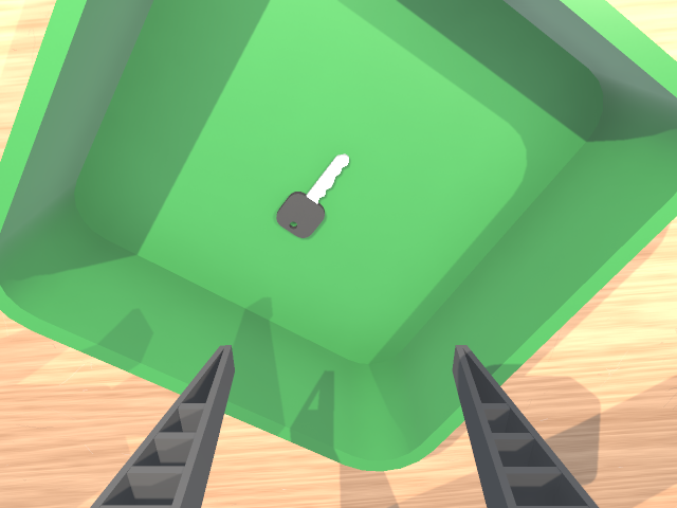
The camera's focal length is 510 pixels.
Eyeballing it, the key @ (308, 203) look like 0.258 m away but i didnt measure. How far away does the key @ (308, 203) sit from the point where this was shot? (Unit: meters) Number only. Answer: 0.251
